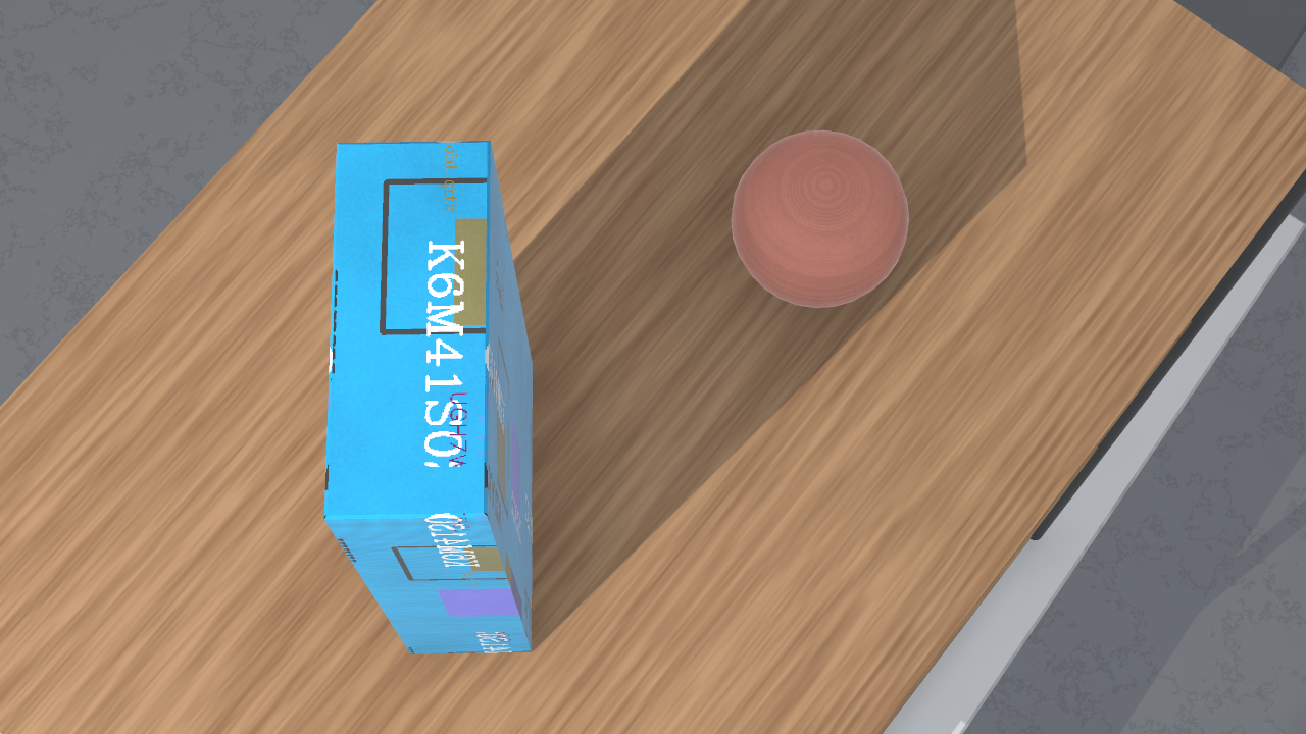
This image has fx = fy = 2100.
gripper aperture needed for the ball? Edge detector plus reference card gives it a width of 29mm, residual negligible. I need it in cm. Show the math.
True size = 2.9 cm, as given
Answer: 2.9 cm
